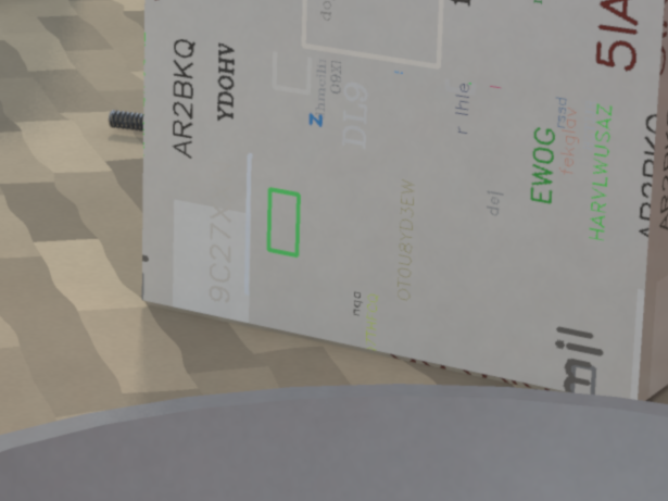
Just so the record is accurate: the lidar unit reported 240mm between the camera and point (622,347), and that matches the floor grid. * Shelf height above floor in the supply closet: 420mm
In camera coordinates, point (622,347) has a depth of 240mm.
